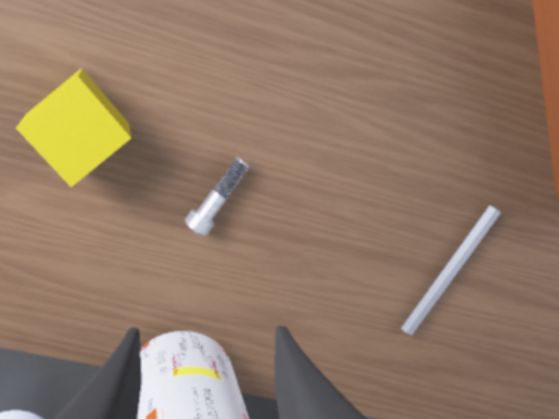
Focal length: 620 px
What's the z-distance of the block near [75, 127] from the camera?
roughly 23.2cm
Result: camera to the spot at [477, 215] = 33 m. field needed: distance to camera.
About 32.7cm, going by the photo. Is 33 m a typo?
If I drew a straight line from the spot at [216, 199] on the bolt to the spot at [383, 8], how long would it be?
roughly 11.2cm
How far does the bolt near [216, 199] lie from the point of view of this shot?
roughly 27.8cm
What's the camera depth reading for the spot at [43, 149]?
roughly 23.2cm
